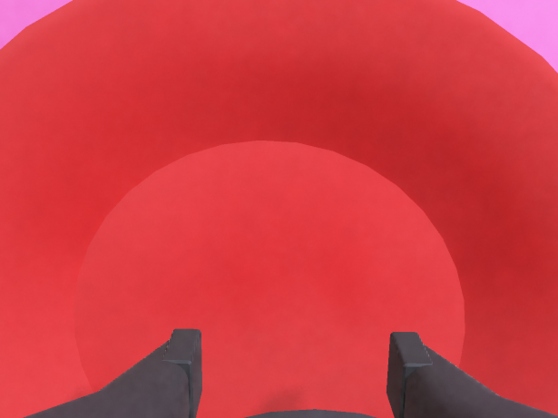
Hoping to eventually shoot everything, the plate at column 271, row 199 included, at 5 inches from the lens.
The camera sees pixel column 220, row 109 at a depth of 5 inches.
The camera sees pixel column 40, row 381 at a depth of 6 inches.
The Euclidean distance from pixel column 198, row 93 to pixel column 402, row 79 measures 2 inches.
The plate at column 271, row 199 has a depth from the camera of 6 inches.
